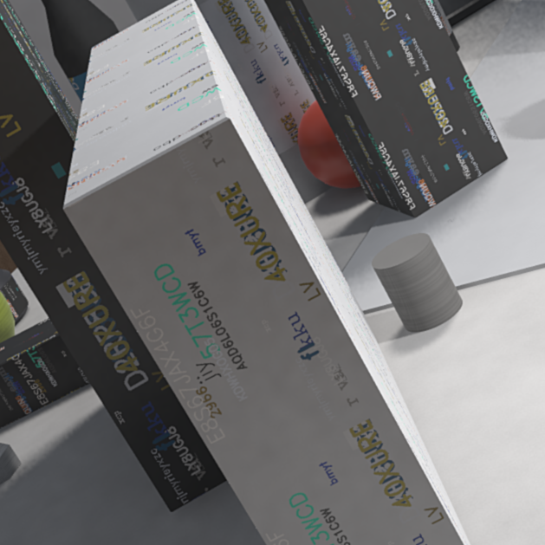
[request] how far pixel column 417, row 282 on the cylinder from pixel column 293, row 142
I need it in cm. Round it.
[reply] 29 cm.
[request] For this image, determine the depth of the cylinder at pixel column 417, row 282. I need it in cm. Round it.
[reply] 67 cm.
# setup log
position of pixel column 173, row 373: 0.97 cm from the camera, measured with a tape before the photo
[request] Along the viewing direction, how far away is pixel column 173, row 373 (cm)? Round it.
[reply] 0.97 cm can't be right. It looks like about 42 cm.
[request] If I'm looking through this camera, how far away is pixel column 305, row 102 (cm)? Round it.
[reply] 95 cm.
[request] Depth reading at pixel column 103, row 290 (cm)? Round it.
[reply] 61 cm.
